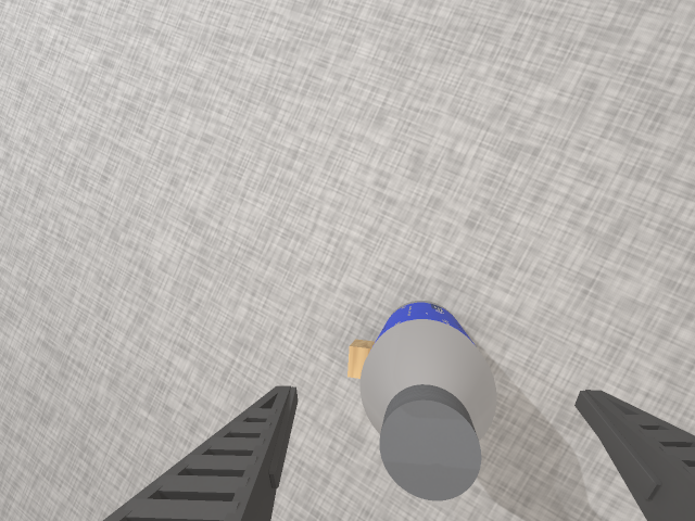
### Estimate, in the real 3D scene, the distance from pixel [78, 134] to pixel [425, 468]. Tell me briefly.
Roughly 42.6 cm in a straight line.

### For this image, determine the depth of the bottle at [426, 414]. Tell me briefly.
It's roughly 9.4 cm from the lens.

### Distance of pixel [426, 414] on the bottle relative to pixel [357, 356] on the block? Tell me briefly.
Estimated: 13.8 cm.

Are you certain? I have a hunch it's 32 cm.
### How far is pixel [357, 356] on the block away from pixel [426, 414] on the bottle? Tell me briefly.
I get 13.8 cm.

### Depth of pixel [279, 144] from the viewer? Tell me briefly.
27.1 cm from the camera.

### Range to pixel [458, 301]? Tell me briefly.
Looks like 23.6 cm.

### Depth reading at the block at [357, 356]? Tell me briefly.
That's 22.9 cm.

